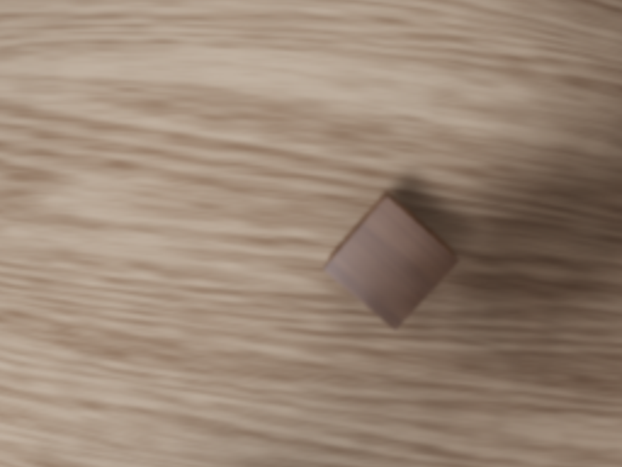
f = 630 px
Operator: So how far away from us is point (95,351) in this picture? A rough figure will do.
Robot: The camera is 10 in from point (95,351).
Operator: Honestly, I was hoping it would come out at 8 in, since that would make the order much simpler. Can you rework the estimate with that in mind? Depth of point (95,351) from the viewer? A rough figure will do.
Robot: It's 10 in away.
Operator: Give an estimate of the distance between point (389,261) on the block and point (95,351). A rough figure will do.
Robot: The distance is about 5 in.
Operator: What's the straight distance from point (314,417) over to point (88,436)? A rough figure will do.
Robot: ~4 in
